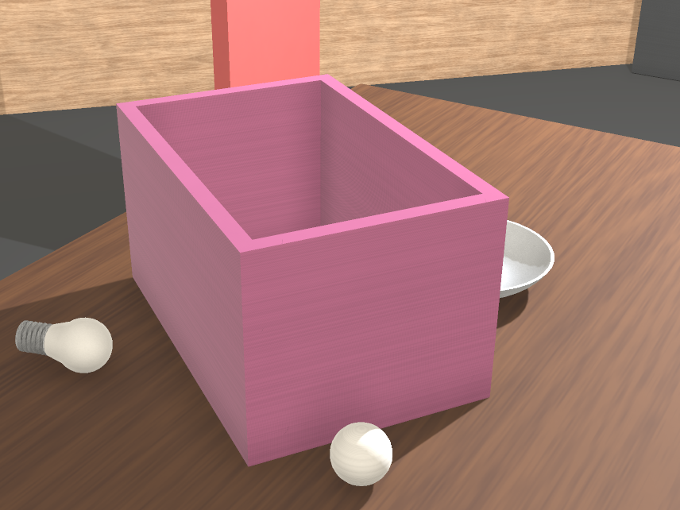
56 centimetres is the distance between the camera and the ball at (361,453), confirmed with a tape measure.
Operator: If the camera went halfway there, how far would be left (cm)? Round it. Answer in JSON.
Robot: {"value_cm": 28}
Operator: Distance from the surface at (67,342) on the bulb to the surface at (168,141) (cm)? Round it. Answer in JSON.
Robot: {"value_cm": 17}
